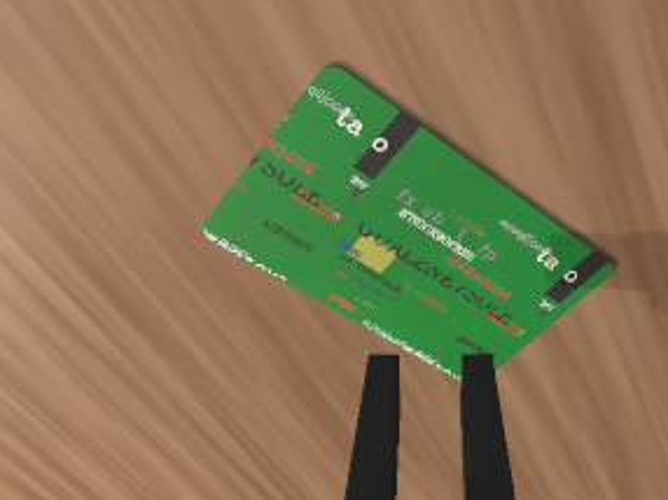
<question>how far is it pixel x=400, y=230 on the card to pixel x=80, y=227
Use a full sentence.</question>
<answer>In the real scene, pixel x=400, y=230 on the card and pixel x=80, y=227 are separated by 74 mm, point to point.</answer>
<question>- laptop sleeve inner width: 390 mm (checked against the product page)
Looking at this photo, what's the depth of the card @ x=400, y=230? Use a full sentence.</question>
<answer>Seen from the camera, the card @ x=400, y=230 lies at a depth of 175 mm.</answer>
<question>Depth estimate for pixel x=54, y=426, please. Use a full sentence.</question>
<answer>Pixel x=54, y=426 sits 226 mm from the camera.</answer>
